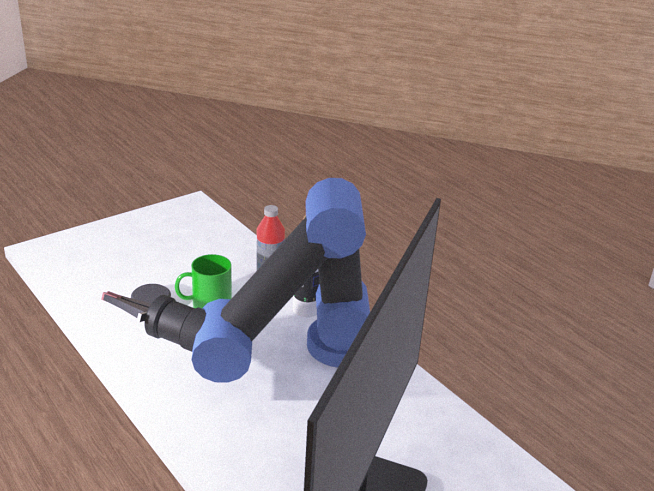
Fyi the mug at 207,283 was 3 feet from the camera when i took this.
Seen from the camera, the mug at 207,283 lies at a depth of 3 feet.
